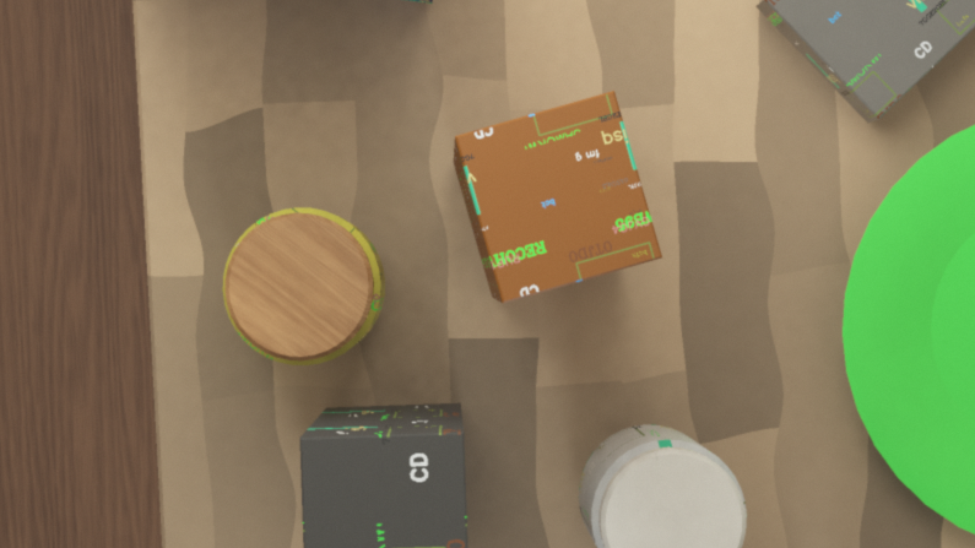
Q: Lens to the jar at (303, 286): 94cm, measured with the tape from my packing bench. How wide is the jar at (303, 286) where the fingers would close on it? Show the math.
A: Distance ~ 94.0 cm (from the question)
Edges: (247, 341), (359, 229)
Size in pixels = sqrt((359 - 247)**2 + (341 - 229)**2) = 158 px
Focal length ~ 2110 px
Real size = distance * size in pixels / focal length = 94.0 * 158 / 2110 = 7.0 cm
